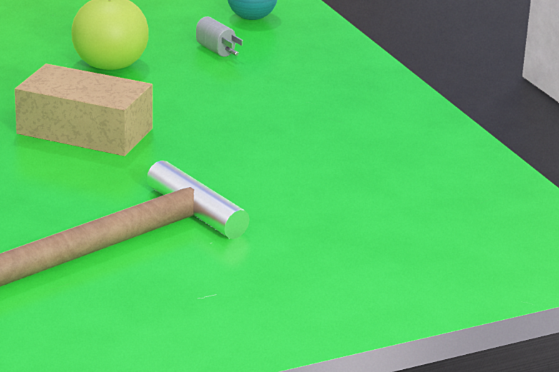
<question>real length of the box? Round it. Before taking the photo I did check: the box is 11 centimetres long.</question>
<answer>11 centimetres</answer>
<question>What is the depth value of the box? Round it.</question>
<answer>Approx. 124 centimetres</answer>
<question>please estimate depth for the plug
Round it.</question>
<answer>Approx. 141 centimetres</answer>
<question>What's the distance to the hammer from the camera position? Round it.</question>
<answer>Approx. 109 centimetres</answer>
